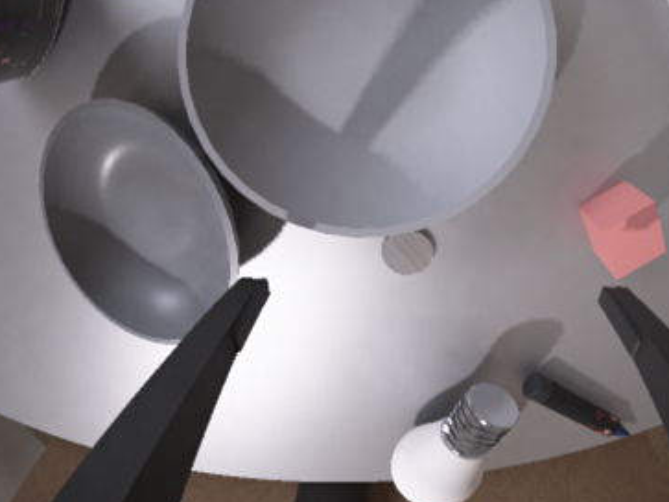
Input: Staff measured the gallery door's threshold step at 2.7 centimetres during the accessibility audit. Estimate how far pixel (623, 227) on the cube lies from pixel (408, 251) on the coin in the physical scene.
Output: about 7.7 centimetres
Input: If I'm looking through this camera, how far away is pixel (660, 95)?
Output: about 9.3 centimetres
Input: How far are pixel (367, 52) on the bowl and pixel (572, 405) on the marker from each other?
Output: about 17.8 centimetres
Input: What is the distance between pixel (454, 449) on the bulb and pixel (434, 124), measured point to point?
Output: about 13.1 centimetres
